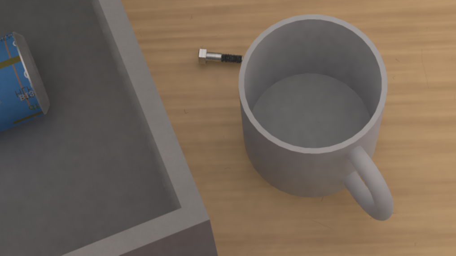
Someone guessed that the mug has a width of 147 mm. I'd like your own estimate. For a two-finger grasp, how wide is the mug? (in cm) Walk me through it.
Distance ≈ 70.9 cm
Edge pixels: (242, 122), (382, 115)
Apparent span = sqrt((382 - 242)^2 + (122 - 115)^2) = 140 px
Focal length ≈ 1300 px
Physical span = distance * apparent span / focal length = 70.9 * 140 / 1300 = 7.6 cm
